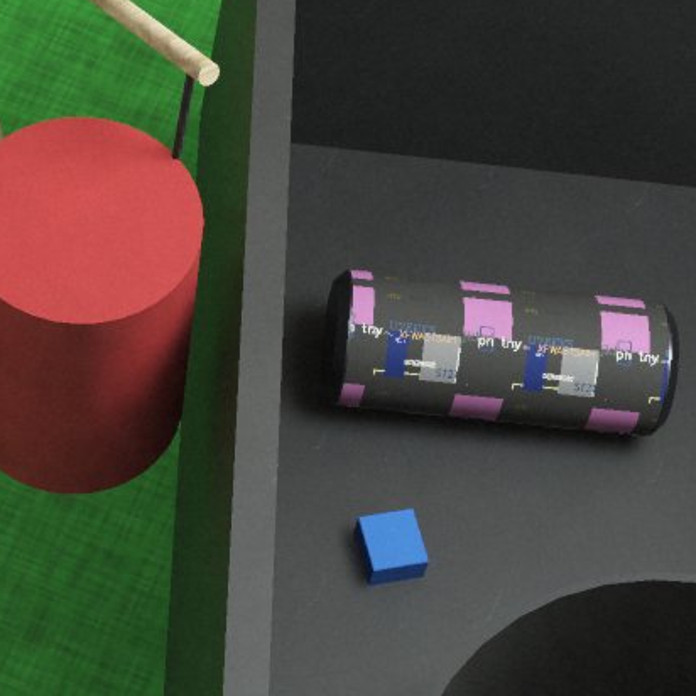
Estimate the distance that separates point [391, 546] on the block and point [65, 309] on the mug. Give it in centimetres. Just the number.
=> 24.8
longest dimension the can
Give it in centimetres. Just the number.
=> 13.7
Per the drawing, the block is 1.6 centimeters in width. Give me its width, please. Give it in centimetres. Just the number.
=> 1.6
